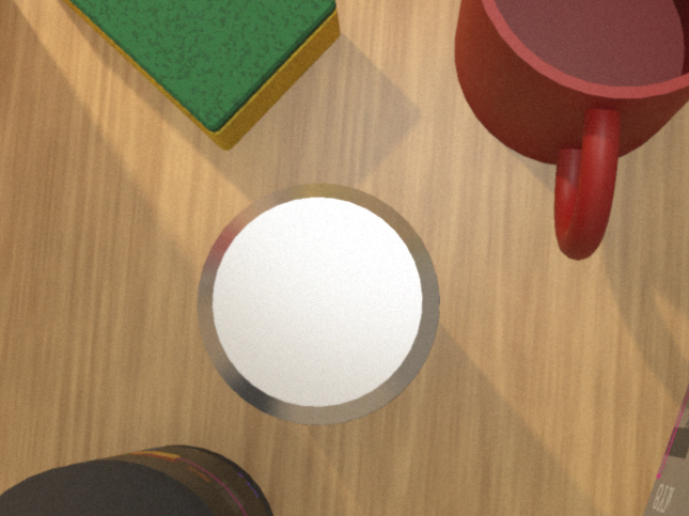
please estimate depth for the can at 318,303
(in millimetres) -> 259
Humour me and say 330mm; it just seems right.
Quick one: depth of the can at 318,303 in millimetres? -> 259
